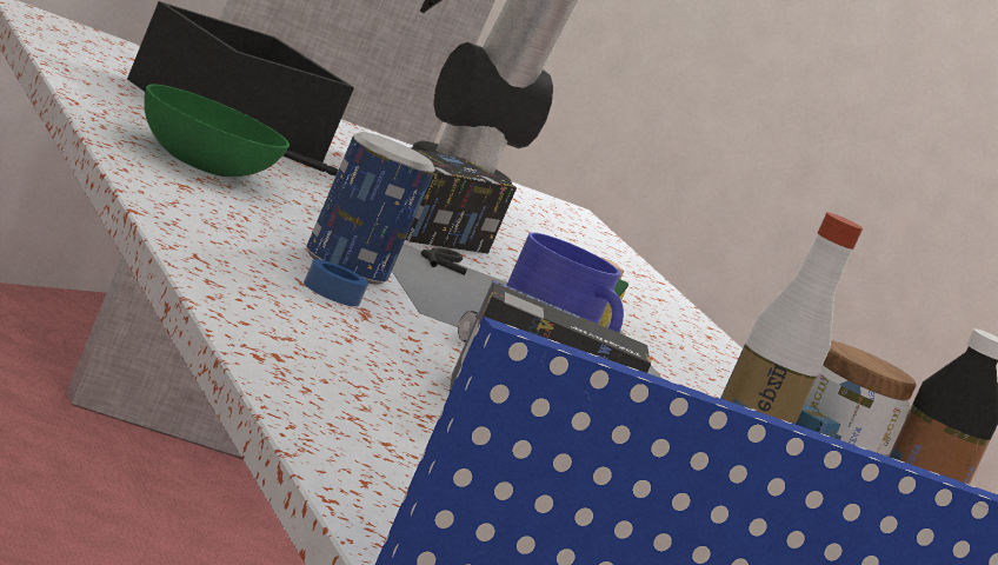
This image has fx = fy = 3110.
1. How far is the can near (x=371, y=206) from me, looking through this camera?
2.56 metres.
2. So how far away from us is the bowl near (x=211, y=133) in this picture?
2.7 metres.
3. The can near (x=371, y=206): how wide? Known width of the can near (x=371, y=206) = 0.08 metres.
0.08 metres.
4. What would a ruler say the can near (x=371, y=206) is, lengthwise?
0.12 metres.
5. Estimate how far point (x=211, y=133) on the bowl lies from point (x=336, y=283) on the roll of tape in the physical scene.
0.33 metres.
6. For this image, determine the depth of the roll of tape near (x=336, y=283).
2.65 metres.
